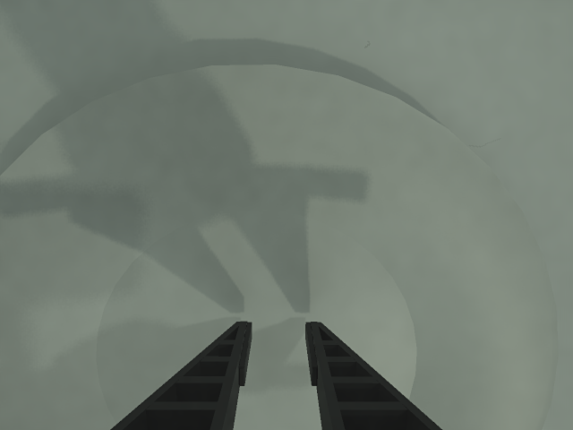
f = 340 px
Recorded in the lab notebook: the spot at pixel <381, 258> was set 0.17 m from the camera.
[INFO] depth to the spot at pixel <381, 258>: 0.17 m.
